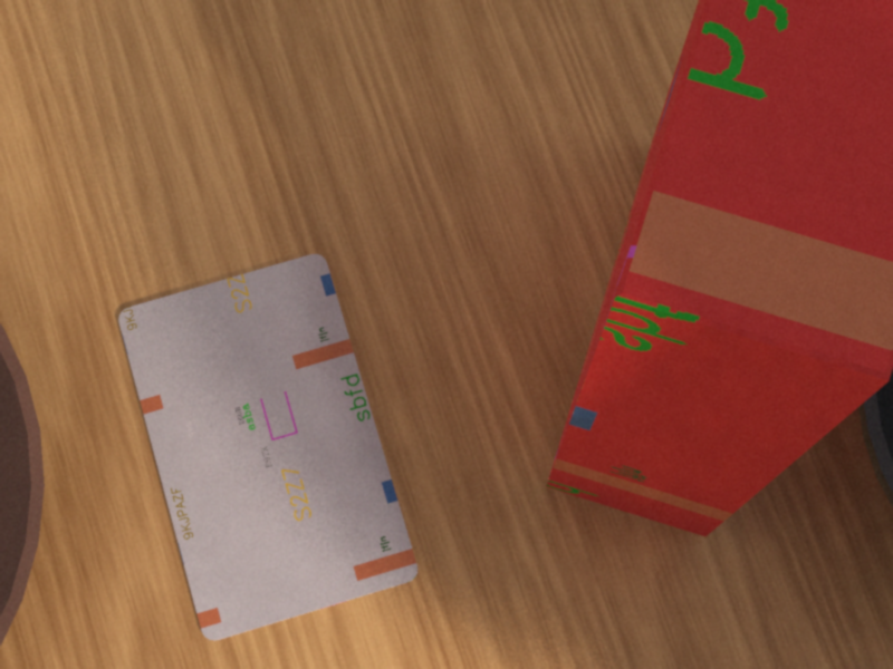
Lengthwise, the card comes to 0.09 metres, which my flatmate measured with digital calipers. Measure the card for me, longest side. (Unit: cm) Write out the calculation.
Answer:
Actual size = 9.0 cm (from the question)
No estimate is needed, so the answer is 9.0 cm.
